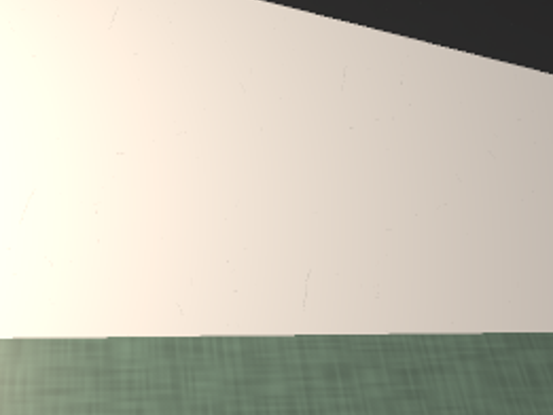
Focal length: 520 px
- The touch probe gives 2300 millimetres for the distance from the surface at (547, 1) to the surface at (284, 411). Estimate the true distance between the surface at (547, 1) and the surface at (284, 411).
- 2300 millimetres
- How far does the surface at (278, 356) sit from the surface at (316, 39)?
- 332 millimetres
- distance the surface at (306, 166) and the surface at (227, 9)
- 197 millimetres
